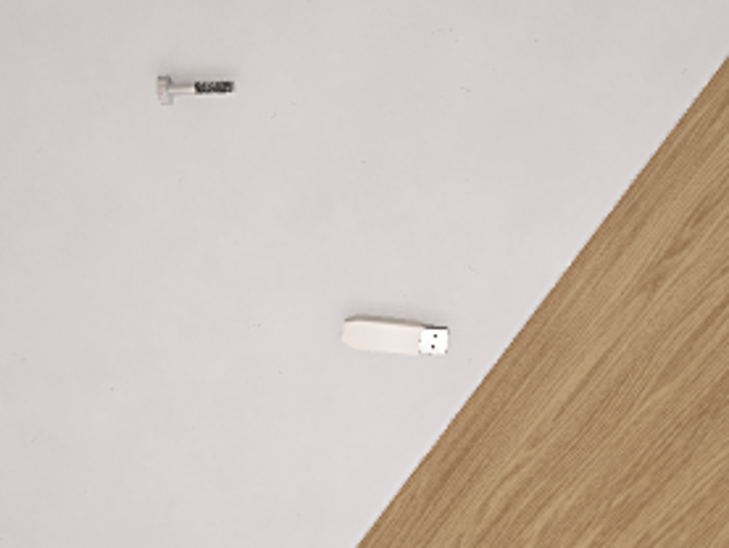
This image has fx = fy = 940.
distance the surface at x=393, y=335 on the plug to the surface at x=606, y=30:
152 mm
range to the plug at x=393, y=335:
416 mm
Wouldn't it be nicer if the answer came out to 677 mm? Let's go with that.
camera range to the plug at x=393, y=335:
416 mm
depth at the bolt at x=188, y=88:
390 mm
